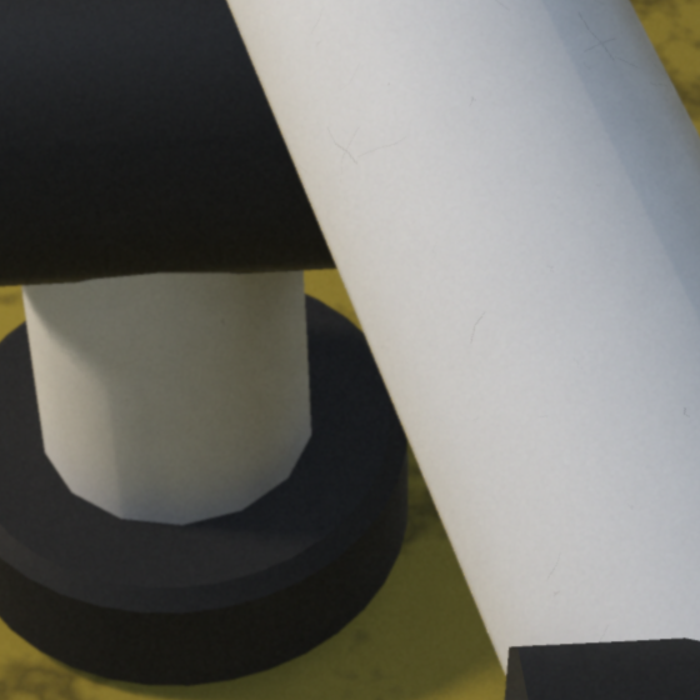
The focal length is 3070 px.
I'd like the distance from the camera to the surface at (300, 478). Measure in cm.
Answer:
About 70.7 centimetres from the camera.
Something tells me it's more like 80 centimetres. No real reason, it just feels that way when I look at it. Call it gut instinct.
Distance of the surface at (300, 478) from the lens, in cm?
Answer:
70.7 centimetres or so.
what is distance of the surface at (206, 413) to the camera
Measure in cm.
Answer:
Its depth is about 67.4 centimetres.
